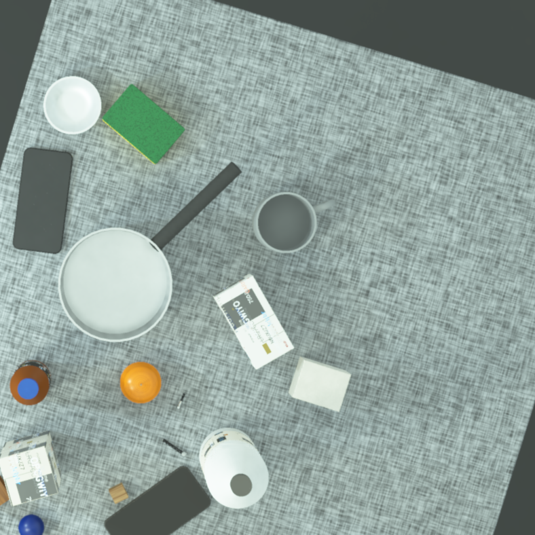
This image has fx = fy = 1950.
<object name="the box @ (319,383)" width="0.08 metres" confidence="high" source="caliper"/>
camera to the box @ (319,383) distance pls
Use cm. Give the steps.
Physical span: about 8.0 cm (from the question)
Edge pixels: (294, 376), (345, 392)
Apparent span = sqrt((345 - 294)^2 + (392 - 376)^2) = 53 px
Distance = focal length * physical span / apparent span = 1950 * 8.0 / 53 = 294.3 cm
